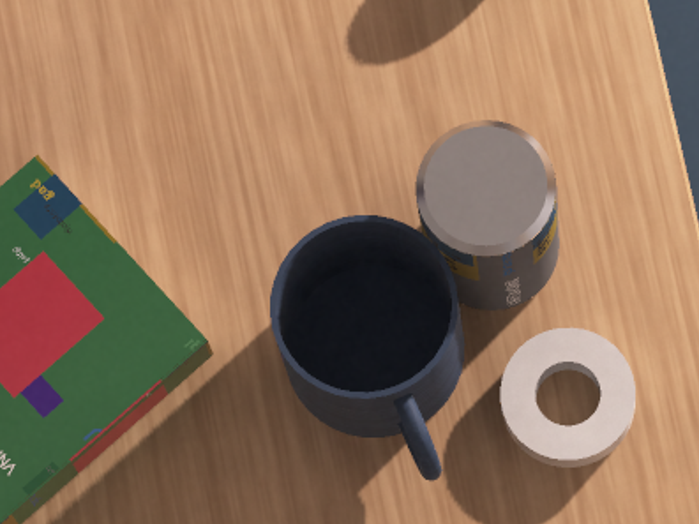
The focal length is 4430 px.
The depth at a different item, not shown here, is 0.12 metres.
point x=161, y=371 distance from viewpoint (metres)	2.2
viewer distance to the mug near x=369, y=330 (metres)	2.2
